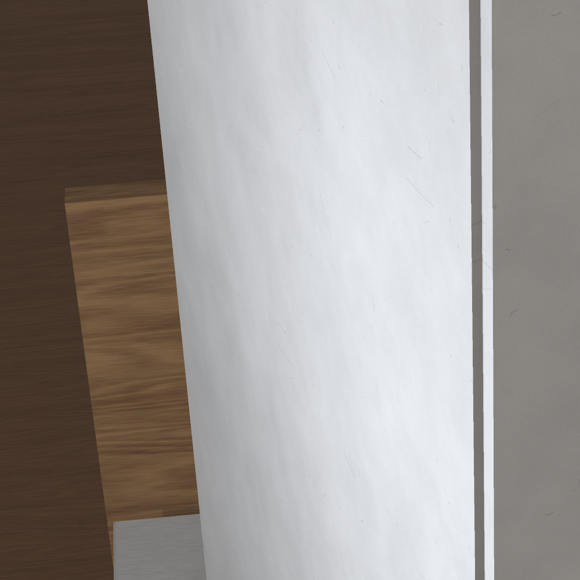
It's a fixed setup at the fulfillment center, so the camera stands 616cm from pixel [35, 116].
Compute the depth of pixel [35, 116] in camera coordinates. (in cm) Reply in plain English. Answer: The scene depth at pixel [35, 116] is 616cm.
